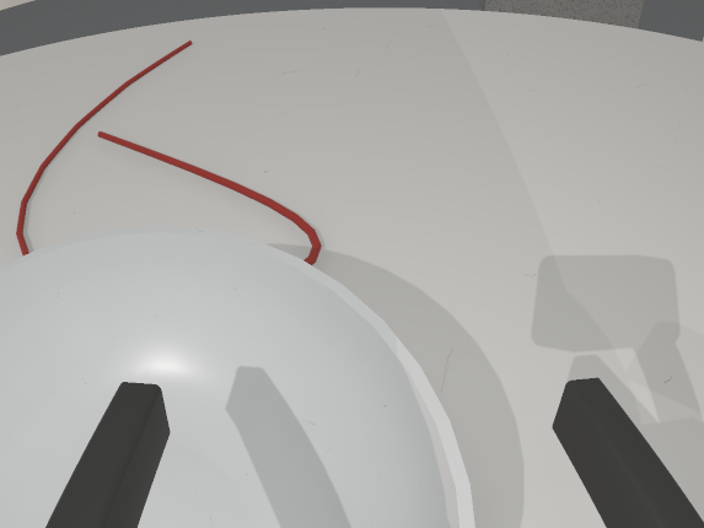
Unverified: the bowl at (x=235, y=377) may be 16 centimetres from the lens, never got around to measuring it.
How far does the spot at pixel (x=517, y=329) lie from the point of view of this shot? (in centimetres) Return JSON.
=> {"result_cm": 16.6}
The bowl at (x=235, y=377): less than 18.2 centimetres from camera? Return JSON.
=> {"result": true}
